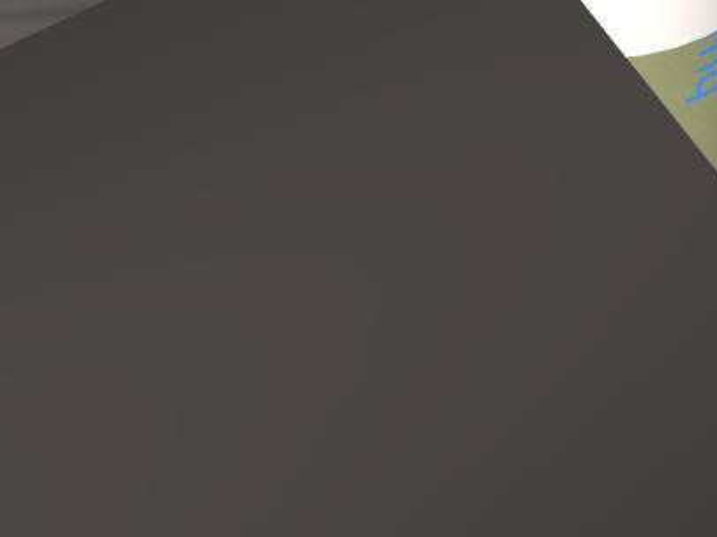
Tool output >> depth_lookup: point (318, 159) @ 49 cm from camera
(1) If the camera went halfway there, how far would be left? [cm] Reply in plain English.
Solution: It works out to 24.5 cm.
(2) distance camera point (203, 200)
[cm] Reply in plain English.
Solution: 48.4 cm.
